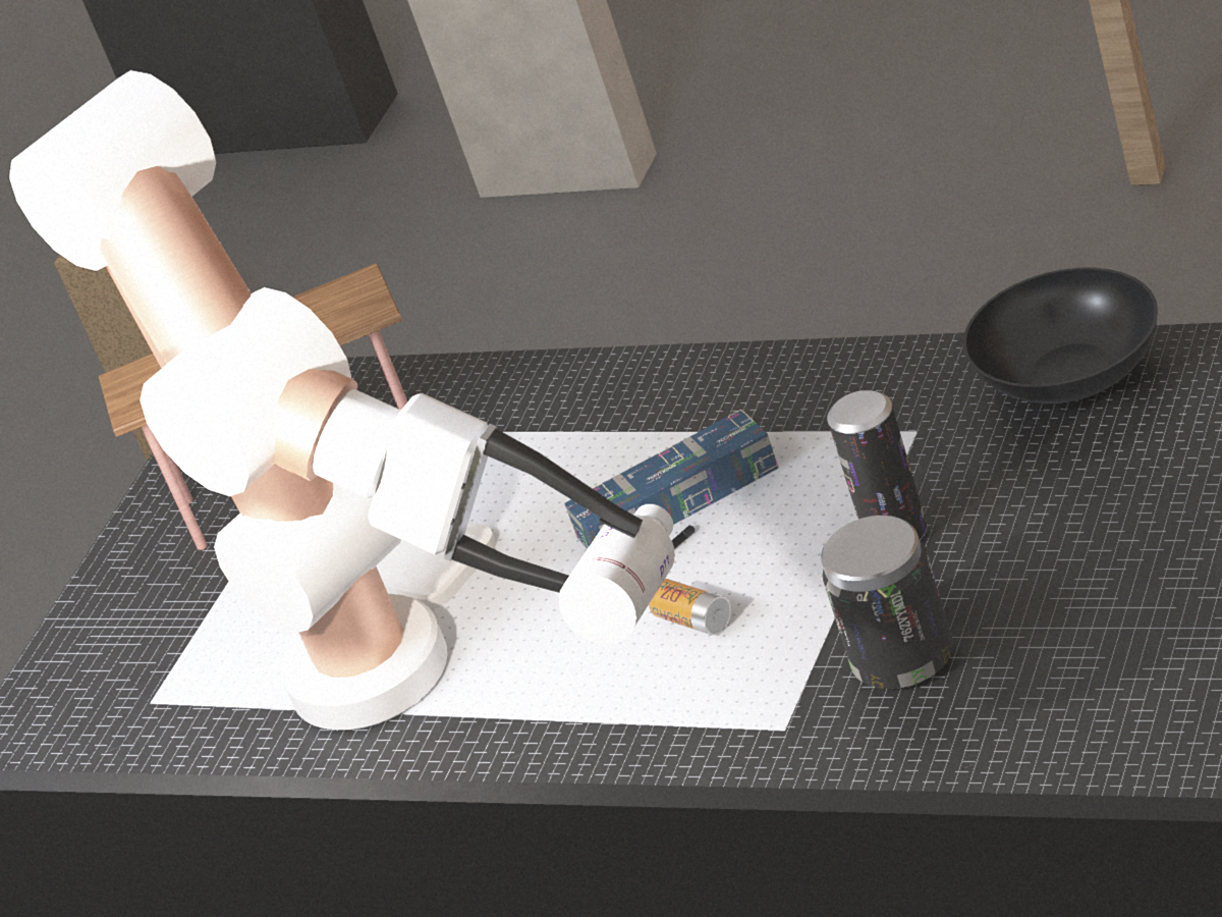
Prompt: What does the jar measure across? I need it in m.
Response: 0.08 meters.

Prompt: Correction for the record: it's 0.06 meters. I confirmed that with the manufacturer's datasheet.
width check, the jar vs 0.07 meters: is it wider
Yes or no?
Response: No.

